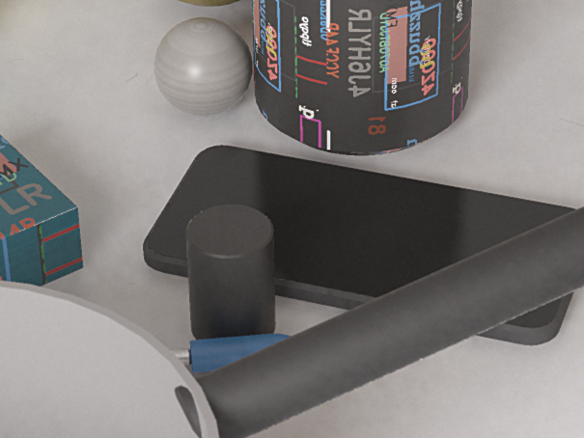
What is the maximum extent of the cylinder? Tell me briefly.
The longest visible dimension of the cylinder is 1.8in.
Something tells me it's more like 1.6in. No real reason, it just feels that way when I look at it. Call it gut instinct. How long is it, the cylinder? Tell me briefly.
The longest visible dimension of the cylinder is 1.8in.
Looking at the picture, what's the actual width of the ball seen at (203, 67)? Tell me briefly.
The true width of the ball seen at (203, 67) is 1.5in.
